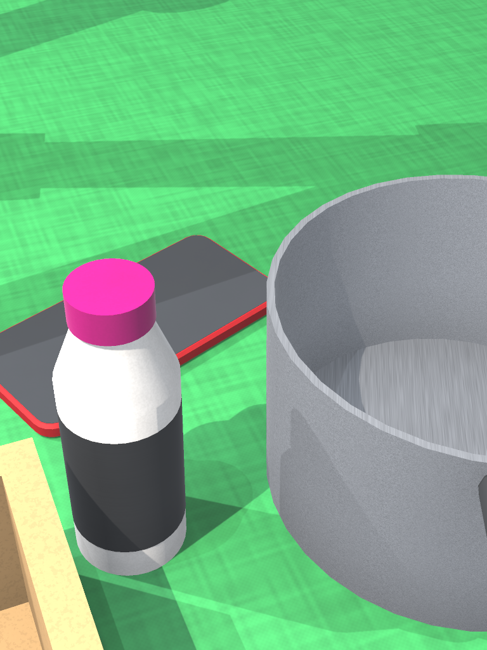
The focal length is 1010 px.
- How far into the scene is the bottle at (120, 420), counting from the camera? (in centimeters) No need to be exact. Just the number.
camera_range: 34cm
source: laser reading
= 34
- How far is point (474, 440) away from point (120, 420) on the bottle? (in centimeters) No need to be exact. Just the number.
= 18
